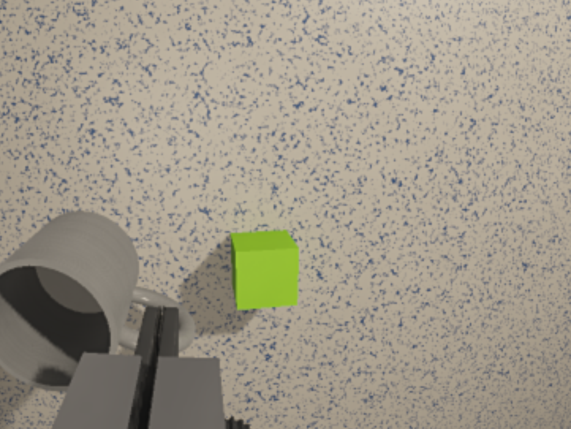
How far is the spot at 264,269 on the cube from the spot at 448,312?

about 16 centimetres

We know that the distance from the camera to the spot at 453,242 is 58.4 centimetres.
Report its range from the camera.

58.4 centimetres

